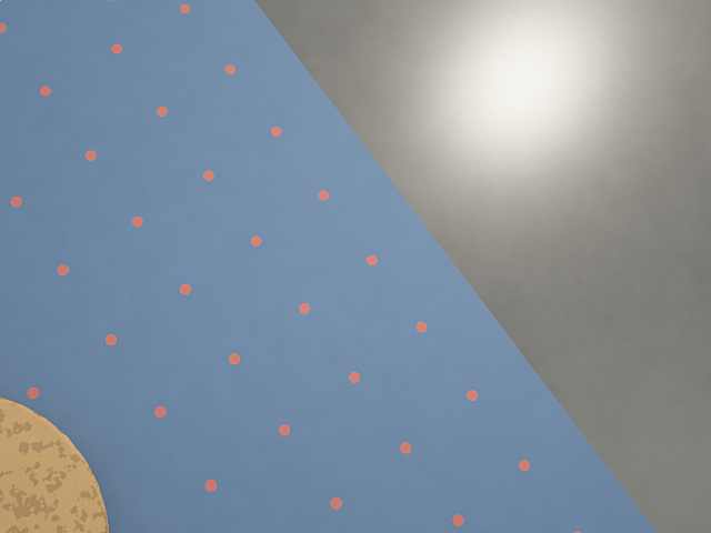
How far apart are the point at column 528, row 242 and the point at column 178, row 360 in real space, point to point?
83.6 centimetres
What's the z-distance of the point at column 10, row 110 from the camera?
20.4 centimetres
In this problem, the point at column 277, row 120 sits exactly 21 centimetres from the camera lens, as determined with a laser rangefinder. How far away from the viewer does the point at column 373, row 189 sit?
20.9 centimetres
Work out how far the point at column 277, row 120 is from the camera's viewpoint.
21 centimetres
